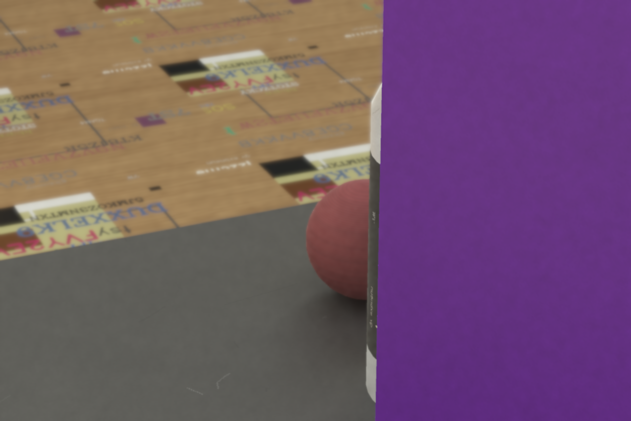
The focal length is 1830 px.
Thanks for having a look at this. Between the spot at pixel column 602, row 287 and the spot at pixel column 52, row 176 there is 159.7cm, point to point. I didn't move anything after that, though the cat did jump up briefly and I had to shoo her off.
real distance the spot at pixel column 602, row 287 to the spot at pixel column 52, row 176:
159.7cm
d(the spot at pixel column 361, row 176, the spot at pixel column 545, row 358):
155.4cm
